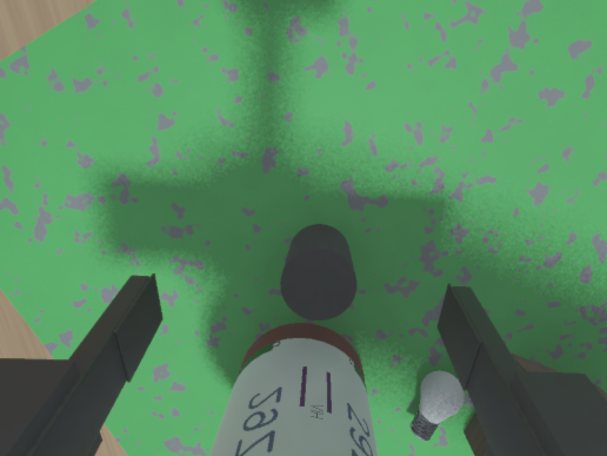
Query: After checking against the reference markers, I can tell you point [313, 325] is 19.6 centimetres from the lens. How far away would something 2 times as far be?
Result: 39.2 centimetres
